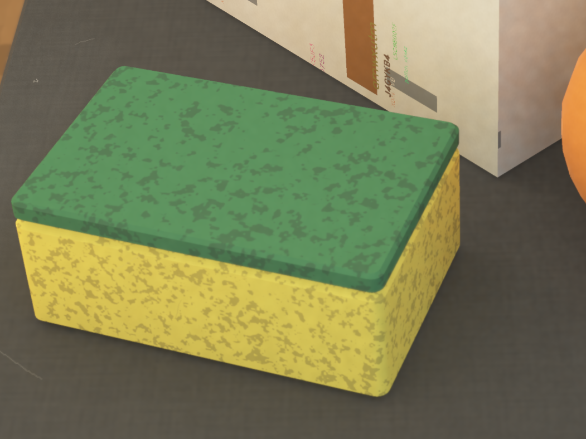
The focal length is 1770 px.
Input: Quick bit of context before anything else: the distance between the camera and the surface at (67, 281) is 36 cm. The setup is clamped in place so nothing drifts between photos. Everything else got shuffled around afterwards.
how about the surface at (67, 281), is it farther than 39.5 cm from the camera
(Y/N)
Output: N.
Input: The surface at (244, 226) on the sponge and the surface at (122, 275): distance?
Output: 2.9 cm.
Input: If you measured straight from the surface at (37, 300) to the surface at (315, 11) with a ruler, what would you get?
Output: 10.8 cm.
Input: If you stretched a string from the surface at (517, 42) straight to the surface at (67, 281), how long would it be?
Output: 10.9 cm.
